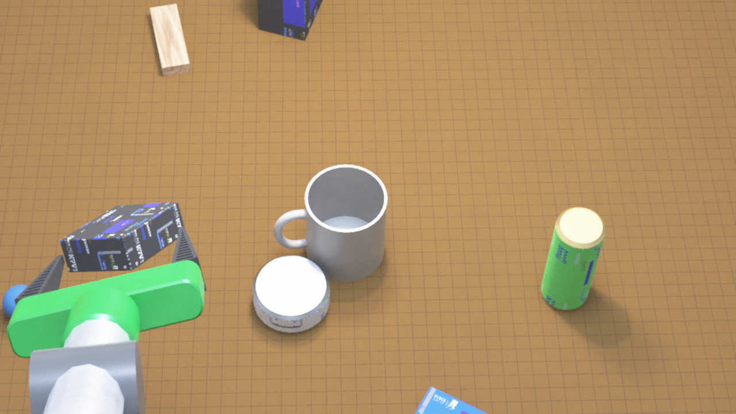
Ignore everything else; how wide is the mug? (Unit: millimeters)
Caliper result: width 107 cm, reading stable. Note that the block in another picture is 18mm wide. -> About 107mm, going by the photo. Is 107 cm a typo?
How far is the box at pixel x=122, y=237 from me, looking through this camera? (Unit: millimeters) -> ~1148mm
